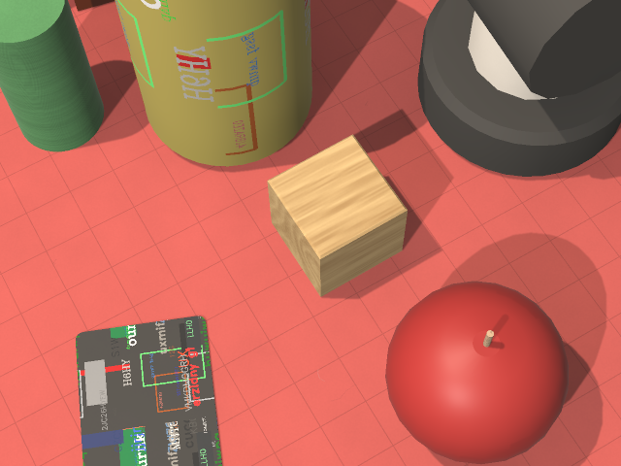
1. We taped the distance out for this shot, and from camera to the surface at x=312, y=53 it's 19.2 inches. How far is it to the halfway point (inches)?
9.6
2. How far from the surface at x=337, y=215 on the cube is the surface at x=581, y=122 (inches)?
4
